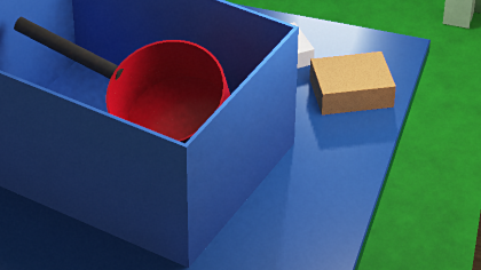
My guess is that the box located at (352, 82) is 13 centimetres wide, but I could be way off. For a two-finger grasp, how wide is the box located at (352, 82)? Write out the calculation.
Distance ≈ 232.5 cm
Opposite edges: (312, 87), (392, 78)
Size in pixels = √((392 − 312)² + (87 − 78)²) = 81 px
Focal length ≈ 1500 px
Real size = distance × size in pixels / focal length = 232.5 × 81 / 1500 = 12.6 cm
